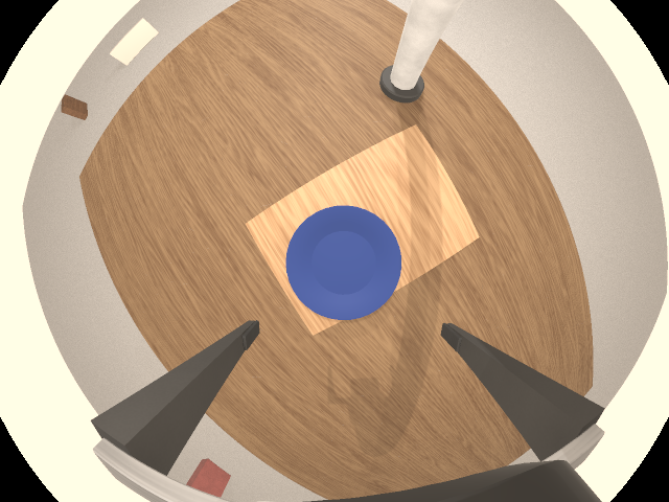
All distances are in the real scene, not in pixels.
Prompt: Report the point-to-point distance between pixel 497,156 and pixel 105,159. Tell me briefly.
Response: approx 42 inches

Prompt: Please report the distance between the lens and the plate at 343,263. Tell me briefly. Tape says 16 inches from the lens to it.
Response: 16 inches from the camera.

